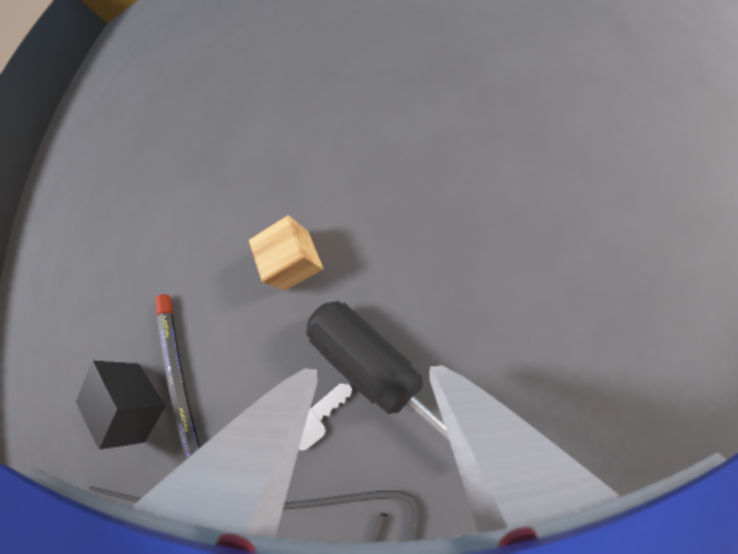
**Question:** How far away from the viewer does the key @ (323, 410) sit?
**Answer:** 15.1 centimeters

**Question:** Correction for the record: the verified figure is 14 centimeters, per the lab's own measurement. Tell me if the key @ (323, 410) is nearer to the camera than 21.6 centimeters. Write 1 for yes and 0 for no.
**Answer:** 1

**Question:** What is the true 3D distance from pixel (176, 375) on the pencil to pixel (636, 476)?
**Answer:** 22.4 centimeters

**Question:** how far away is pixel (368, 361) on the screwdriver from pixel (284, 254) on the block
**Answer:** 5.5 centimeters

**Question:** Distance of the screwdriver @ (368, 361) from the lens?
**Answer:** 12.2 centimeters

